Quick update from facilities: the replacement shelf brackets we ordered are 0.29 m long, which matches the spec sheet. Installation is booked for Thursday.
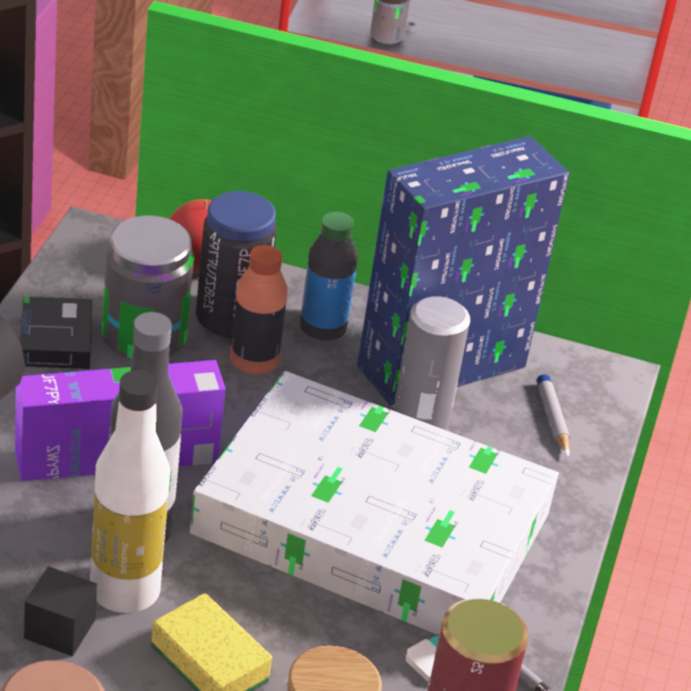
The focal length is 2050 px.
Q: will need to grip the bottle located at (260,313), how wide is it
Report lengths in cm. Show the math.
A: Depth ~ 192.7 cm
Edge pixels: (235, 306), (284, 312)
Size in the image = sqrt((284 - 235)**2 + (312 - 306)**2) = 49 px
Physical size = depth * size in the image / focal length = 192.7 * 49 / 2050 = 4.6 cm
